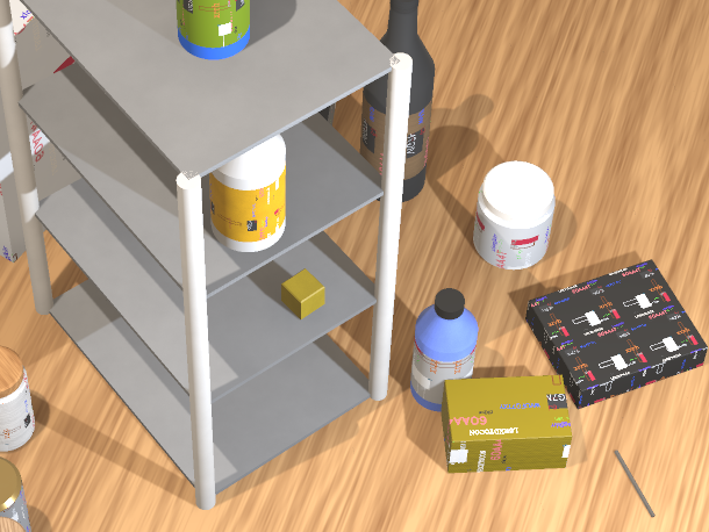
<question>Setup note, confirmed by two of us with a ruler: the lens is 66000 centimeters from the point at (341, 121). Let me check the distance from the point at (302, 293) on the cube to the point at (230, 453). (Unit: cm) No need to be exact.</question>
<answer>Straight line: 22 centimeters.</answer>
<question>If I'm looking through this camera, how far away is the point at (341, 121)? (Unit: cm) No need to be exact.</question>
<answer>Roughly 242 centimeters. The 66000 centimeters figure must have the wrong number or unit.</answer>
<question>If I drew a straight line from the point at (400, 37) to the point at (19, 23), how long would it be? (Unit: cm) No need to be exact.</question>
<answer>About 40 centimeters apart.</answer>
